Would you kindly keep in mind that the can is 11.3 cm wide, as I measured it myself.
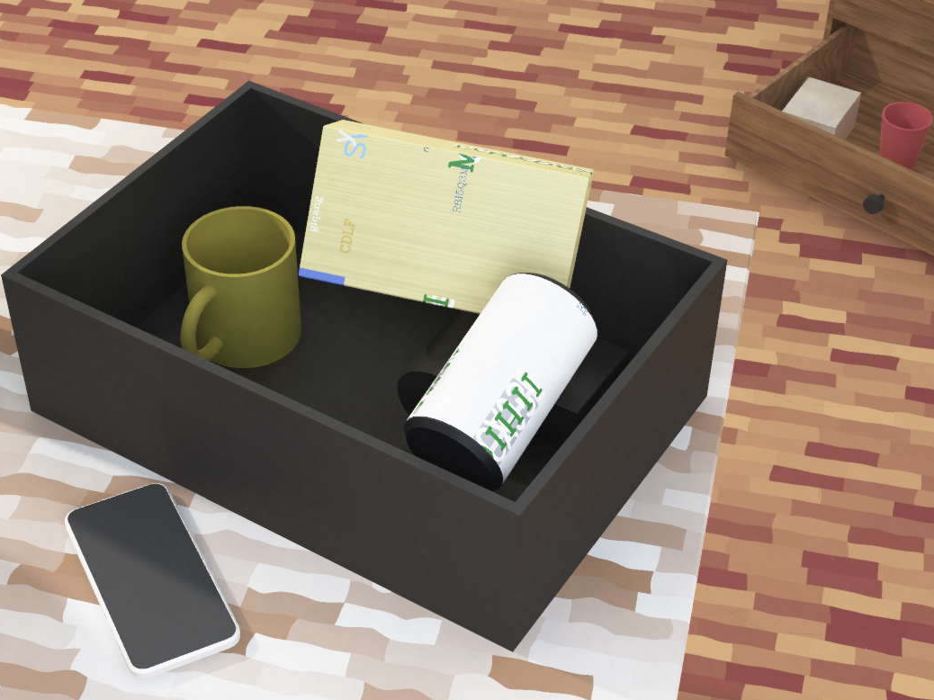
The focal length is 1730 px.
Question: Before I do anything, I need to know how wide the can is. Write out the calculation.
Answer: Physical span ~ 11.3 cm, as given
So the width is 11.3 cm.
